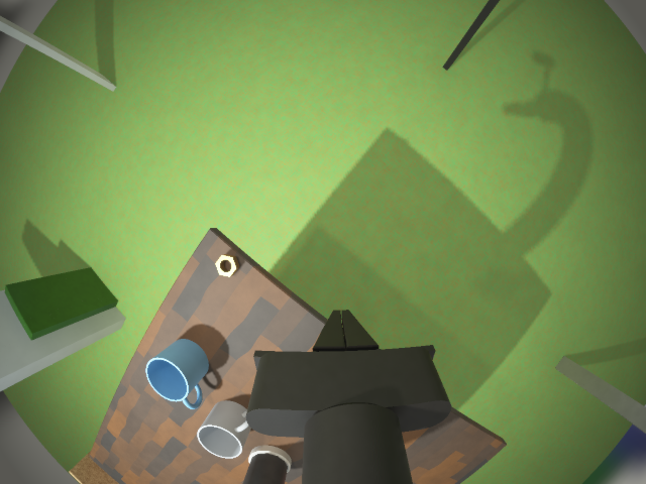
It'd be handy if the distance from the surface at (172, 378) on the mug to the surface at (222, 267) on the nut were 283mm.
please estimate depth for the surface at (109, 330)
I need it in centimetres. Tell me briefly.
Somewhere near 131 cm.

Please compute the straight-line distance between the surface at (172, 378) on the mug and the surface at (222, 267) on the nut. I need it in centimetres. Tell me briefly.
Looks like 24.4 cm.

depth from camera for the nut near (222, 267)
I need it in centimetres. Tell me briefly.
Somewhere near 43.4 cm.

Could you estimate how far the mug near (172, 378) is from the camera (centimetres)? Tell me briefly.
Depth: 42.6 cm.

